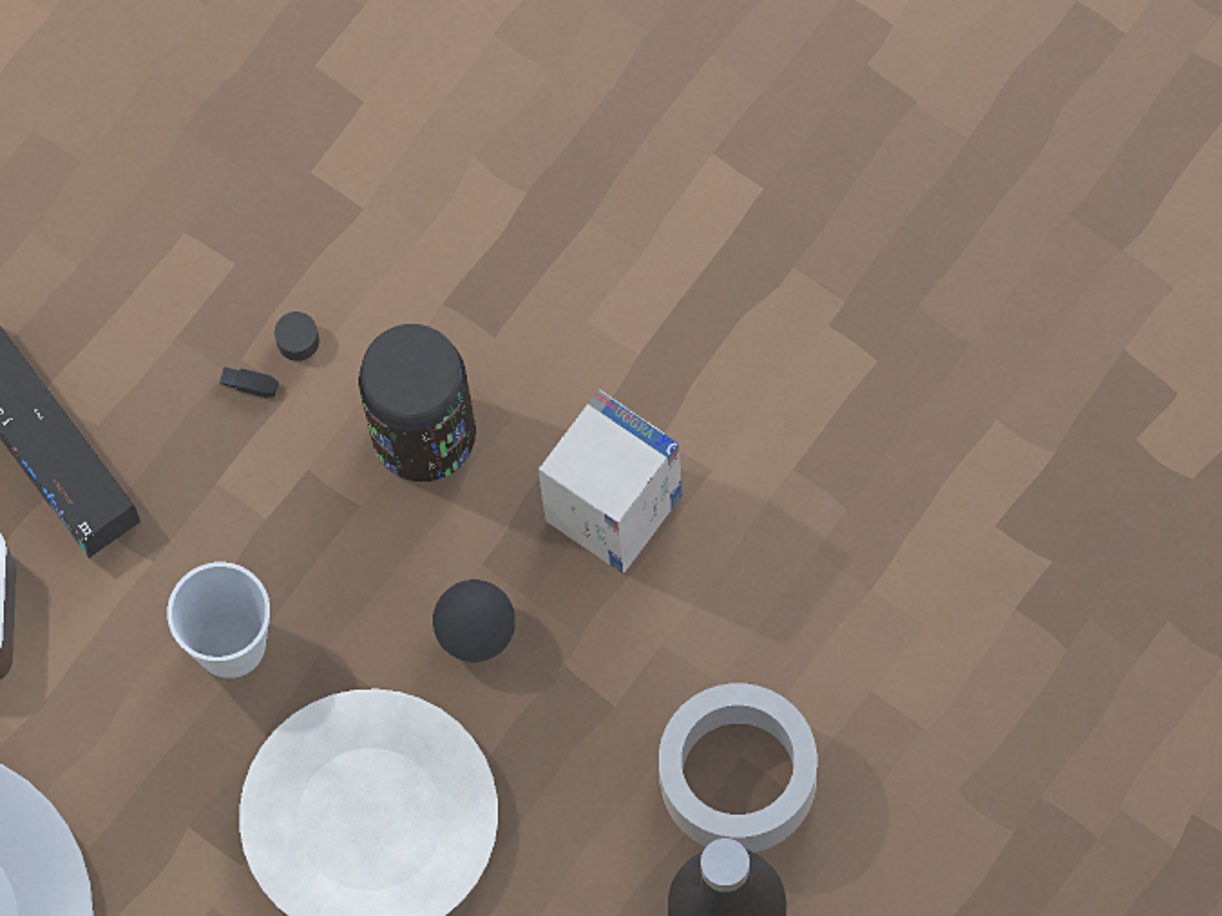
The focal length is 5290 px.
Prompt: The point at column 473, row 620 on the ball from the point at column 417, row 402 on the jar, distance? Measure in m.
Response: 0.16 m or so.

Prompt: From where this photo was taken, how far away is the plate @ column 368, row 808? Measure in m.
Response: Around 3.6 m.

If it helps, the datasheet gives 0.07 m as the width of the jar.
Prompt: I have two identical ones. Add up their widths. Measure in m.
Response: It works out to 0.14 m.

